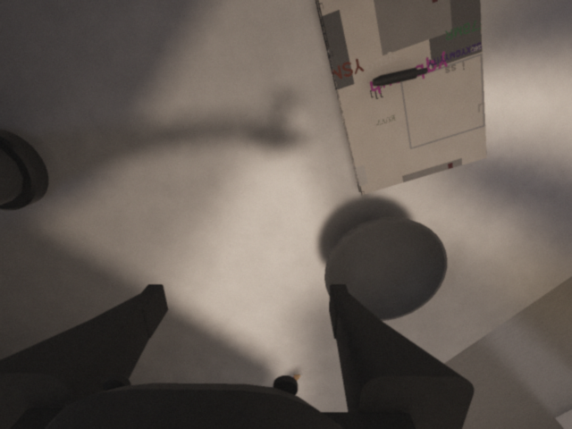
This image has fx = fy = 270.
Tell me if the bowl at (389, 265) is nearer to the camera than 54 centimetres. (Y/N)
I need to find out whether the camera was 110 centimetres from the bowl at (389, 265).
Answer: Y
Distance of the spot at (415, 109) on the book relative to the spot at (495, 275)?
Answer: approx 26.2 centimetres
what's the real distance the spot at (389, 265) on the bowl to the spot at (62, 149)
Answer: About 41.6 centimetres, straight-line.
